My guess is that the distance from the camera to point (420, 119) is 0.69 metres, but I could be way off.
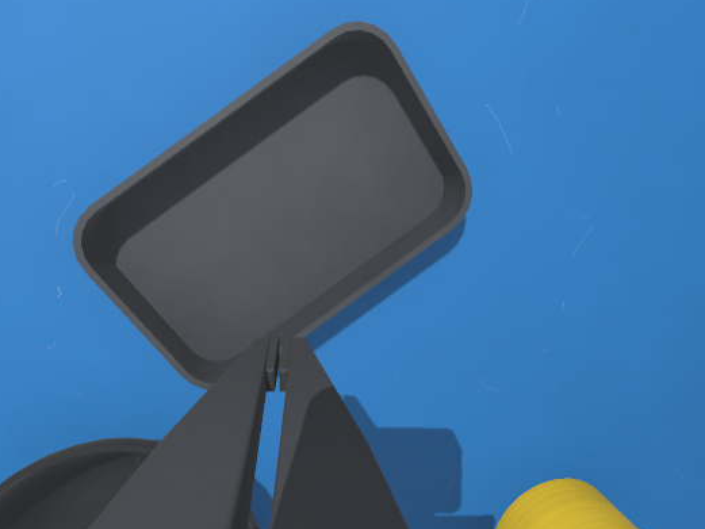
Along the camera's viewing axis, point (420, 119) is 0.24 metres out.
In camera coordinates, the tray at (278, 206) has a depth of 0.25 metres.
